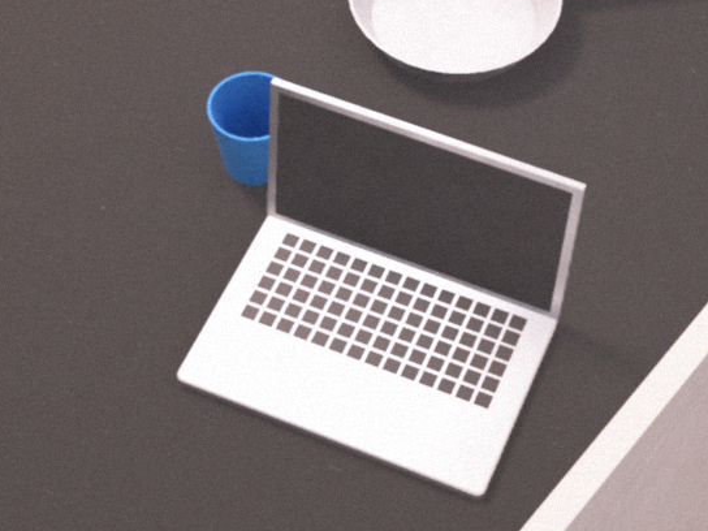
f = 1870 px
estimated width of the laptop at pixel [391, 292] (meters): 0.32
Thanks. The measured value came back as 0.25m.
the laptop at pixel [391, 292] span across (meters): 0.25
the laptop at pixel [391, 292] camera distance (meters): 1.47
